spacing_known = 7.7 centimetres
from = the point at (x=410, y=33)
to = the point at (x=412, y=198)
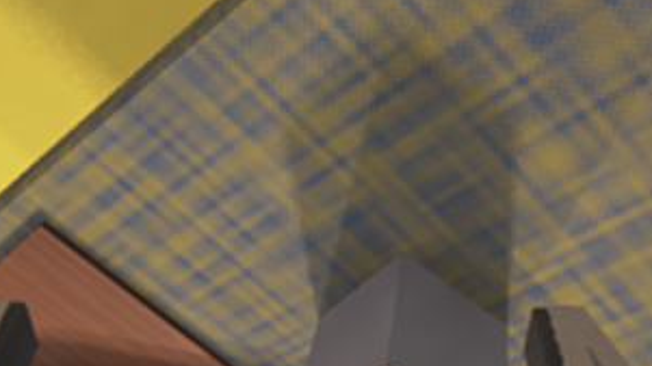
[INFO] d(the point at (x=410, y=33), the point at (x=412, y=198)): 7.7 centimetres.
